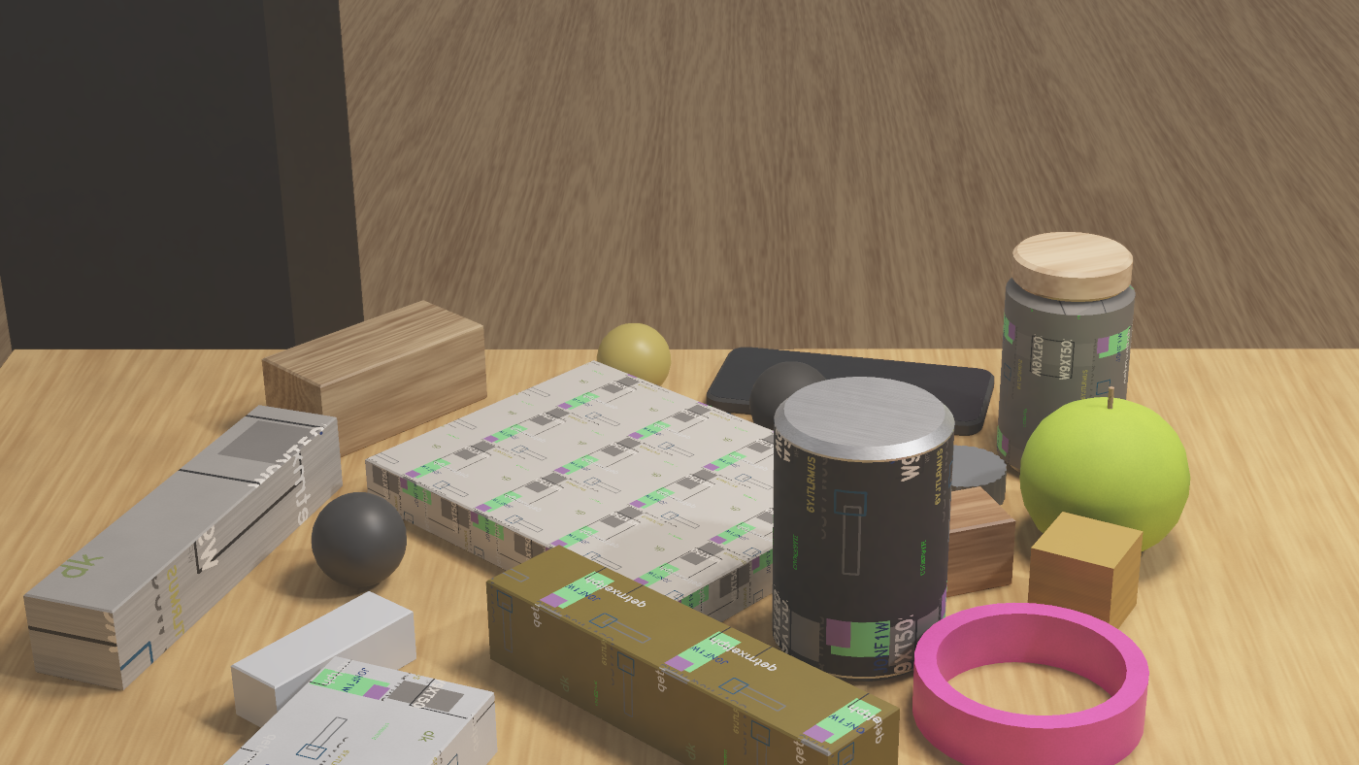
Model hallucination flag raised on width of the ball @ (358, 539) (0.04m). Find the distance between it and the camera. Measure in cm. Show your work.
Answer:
Actual span ≈ 4.1 cm
Edge pixels: (312, 539), (406, 539)
Span in the image = 406 - 312 = 94 px
Focal length ≈ 2140 px
Distance = focal length · actual span / span in the image = 2140 · 4.1 / 94 = 93.3 cm
